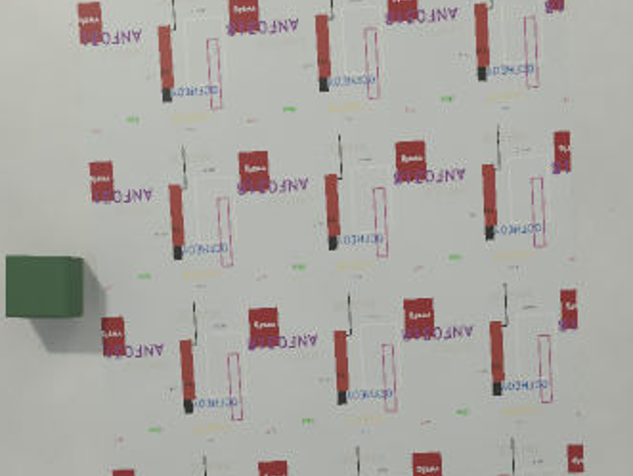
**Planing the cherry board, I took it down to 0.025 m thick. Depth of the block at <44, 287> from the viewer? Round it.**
about 0.36 m

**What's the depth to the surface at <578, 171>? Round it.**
about 0.38 m

